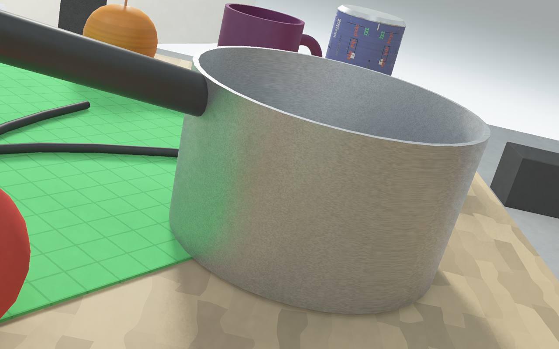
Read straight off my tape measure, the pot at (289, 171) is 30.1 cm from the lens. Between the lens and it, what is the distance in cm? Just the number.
30.1
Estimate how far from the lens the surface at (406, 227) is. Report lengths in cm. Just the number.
31.7
